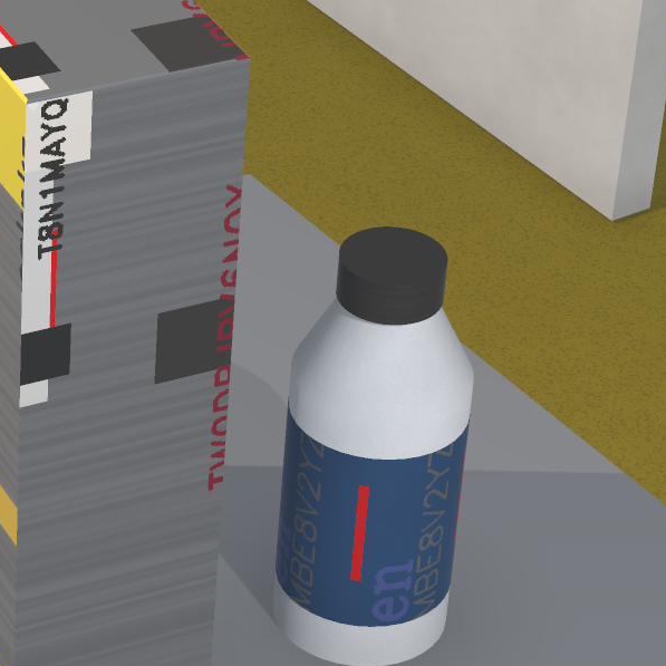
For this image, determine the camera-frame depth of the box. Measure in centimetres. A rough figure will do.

87 centimeters

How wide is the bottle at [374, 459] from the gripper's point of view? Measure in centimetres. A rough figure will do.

5 centimeters

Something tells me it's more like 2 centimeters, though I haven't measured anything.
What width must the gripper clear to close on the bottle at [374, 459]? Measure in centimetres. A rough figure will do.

5 centimeters

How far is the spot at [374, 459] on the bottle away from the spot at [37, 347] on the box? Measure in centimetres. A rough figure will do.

13 centimeters

